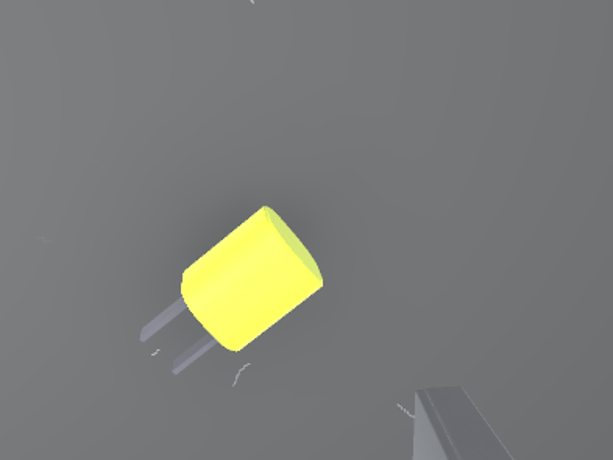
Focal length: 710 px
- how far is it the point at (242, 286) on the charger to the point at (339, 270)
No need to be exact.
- Roughly 4cm in a straight line.
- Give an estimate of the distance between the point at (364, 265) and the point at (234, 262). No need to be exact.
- 4cm
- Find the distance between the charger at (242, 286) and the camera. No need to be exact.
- Depth: 17cm.
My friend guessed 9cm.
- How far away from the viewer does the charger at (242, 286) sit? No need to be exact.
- Depth: 17cm.
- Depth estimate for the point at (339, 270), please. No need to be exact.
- 20cm or so.
